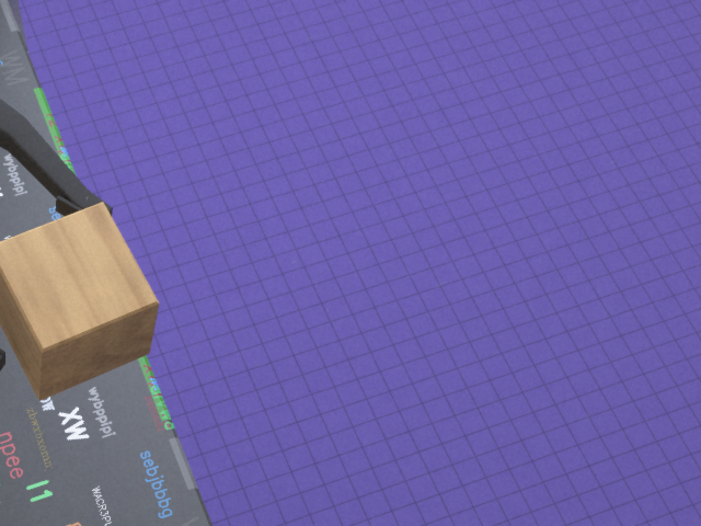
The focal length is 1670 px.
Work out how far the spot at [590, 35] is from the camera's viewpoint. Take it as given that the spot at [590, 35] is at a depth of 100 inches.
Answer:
100 inches
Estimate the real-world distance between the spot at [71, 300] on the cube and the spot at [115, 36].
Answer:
About 64.8 inches
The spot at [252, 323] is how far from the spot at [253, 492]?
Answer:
About 9.9 inches
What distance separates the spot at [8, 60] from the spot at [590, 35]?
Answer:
About 52.3 inches
